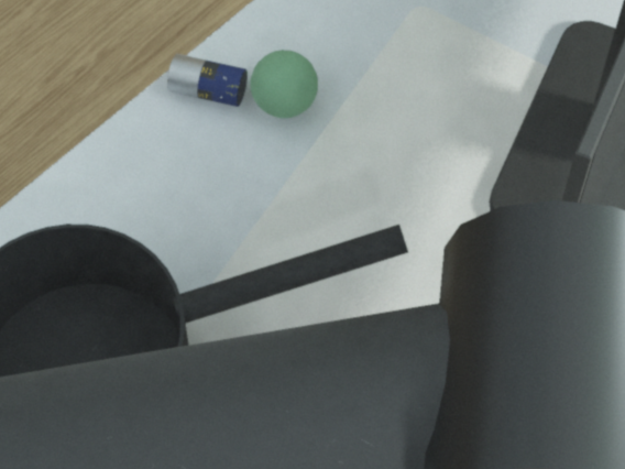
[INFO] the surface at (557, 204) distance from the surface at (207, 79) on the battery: 841 millimeters
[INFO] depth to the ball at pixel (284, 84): 1206 millimeters
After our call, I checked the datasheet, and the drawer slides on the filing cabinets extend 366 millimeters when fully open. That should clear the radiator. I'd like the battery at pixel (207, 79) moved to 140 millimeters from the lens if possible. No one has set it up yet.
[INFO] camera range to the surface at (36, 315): 1165 millimeters
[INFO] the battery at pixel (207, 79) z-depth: 1234 millimeters
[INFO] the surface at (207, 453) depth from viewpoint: 445 millimeters
